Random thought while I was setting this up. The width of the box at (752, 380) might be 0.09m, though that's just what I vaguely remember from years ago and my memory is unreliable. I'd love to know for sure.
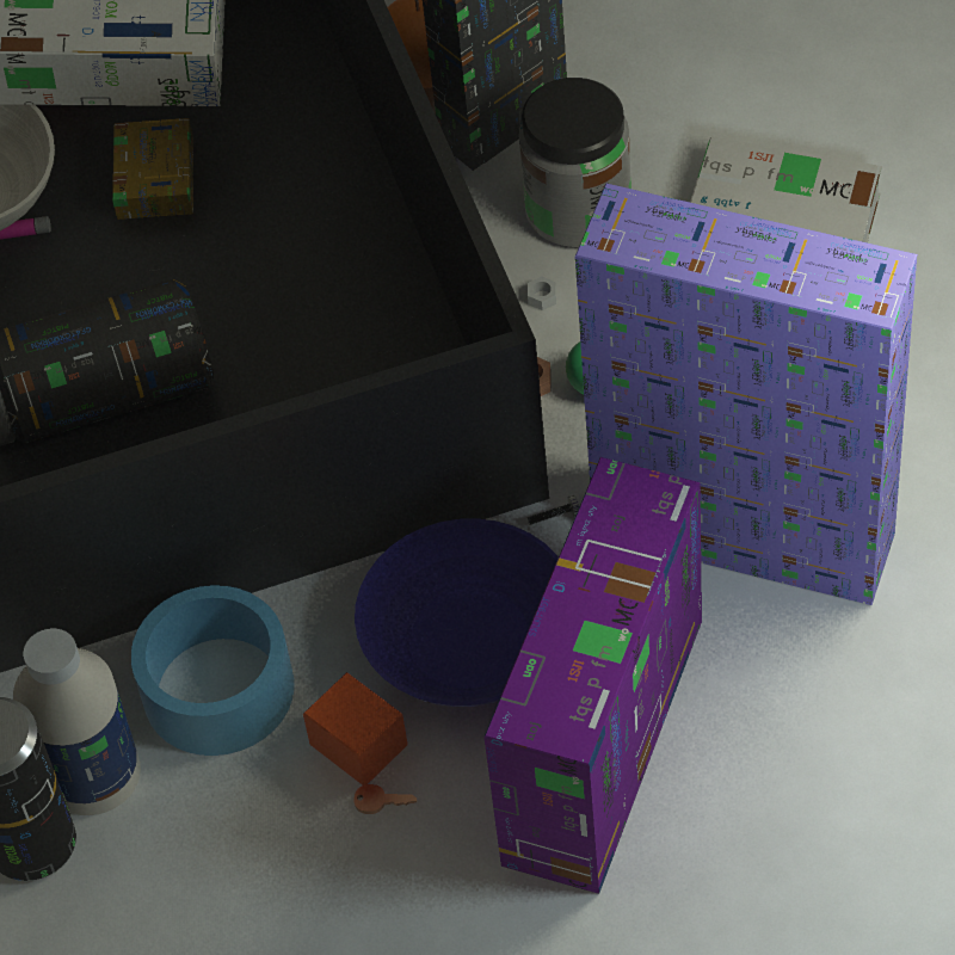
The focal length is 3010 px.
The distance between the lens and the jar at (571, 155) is 2.01m.
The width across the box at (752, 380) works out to 0.2m.
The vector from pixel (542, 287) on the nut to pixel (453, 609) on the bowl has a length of 0.27m.
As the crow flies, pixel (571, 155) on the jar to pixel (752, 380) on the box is 0.32m.
